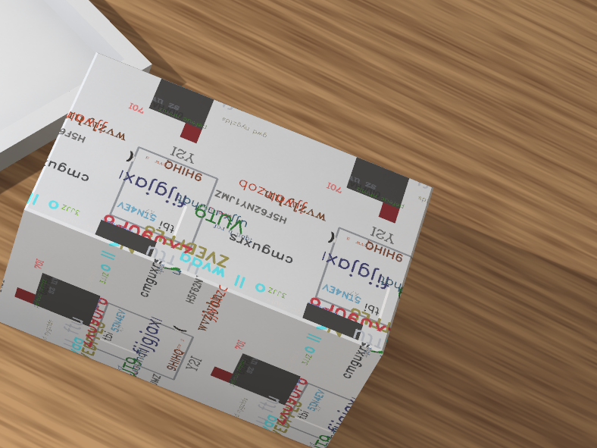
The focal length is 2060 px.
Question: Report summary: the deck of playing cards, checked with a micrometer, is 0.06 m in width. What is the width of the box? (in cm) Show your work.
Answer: Distance ≈ 67.8 cm
Opposite edges: (36, 182), (391, 324)
Span in pixels = √((391 − 36)² + (324 − 182)²) = 382 px
Actual span = distance × span in pixels / focal length = 67.8 × 382 / 2060 = 12.6 cm
